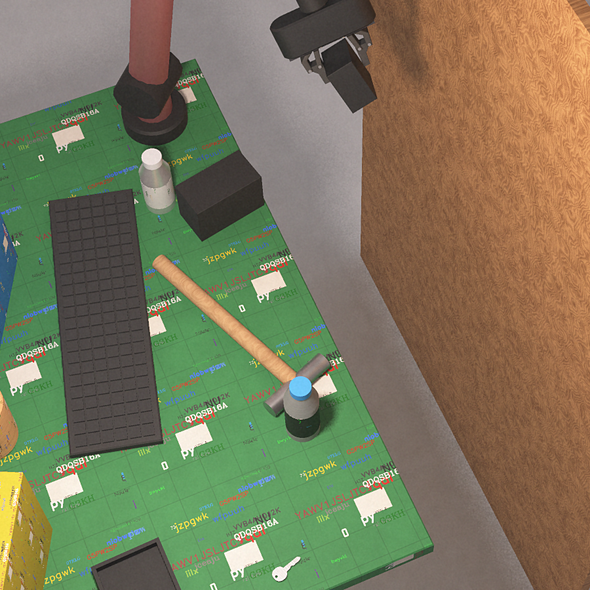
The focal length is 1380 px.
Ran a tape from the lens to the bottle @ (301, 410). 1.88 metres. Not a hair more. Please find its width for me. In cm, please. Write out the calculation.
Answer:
Distance ≈ 188.0 cm (from the question)
Edge pixels: (284, 410), (319, 408)
Apparent span = √((319 - 284)² + (410 - 408)²) = 35 px
Actual span = distance × apparent span / focal length = 188.0 × 35 / 1380 = 4.8 cm
